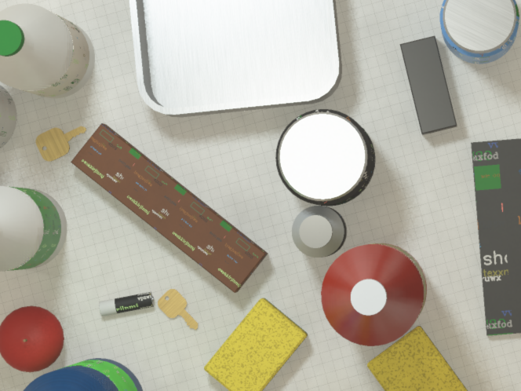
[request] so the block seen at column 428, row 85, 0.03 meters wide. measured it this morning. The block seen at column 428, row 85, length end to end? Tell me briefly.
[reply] 0.08 meters end to end.
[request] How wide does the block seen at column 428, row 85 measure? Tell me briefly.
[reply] 0.03 meters
